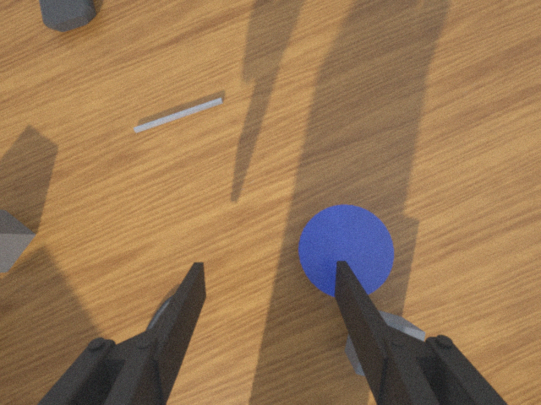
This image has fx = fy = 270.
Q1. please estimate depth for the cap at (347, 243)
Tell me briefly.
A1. Looks like 0.162 m.

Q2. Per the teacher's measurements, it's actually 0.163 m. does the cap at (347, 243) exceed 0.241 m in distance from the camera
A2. no

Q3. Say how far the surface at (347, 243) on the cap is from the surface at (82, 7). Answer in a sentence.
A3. It comes to 0.254 m.

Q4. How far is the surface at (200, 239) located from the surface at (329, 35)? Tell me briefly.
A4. Straight line: 0.172 m.

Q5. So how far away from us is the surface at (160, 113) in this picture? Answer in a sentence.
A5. It's 0.197 m away.

